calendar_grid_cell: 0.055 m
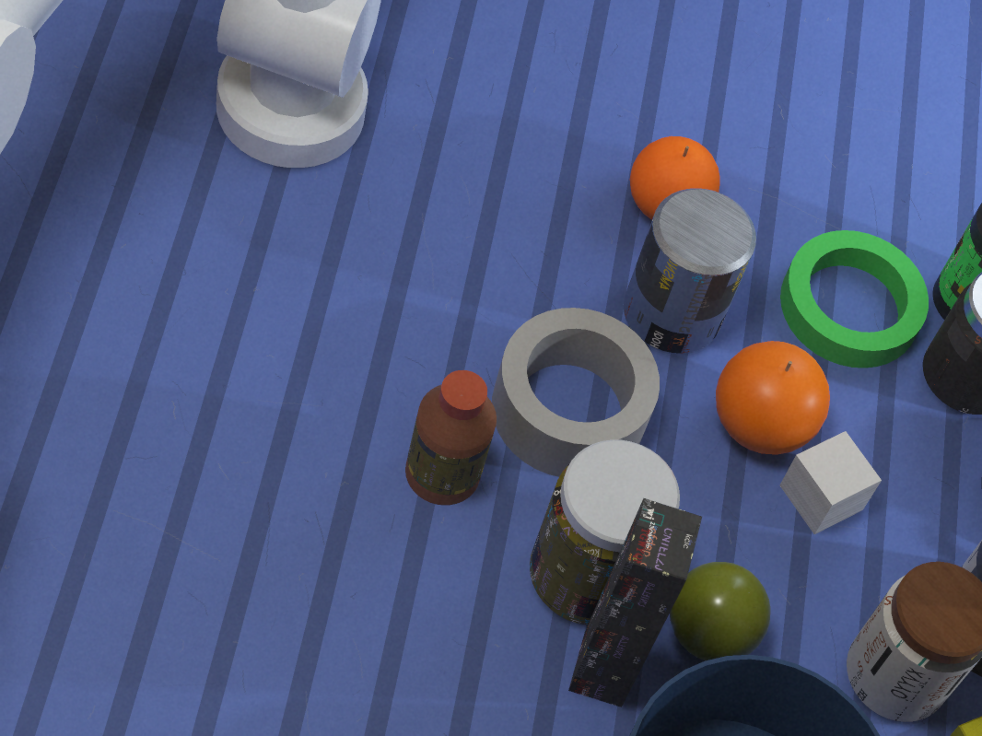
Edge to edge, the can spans 0.07 m.
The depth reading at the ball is 1.33 m.
